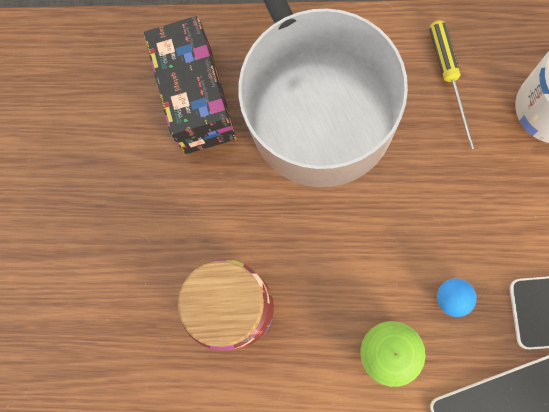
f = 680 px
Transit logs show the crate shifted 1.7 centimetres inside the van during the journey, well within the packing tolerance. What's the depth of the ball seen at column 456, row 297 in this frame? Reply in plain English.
About 69 centimetres from the camera.
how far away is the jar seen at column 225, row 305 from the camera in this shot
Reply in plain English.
About 63.7 centimetres from the camera.
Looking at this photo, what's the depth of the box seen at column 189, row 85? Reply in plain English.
Roughly 71.2 centimetres from the viewpoint.
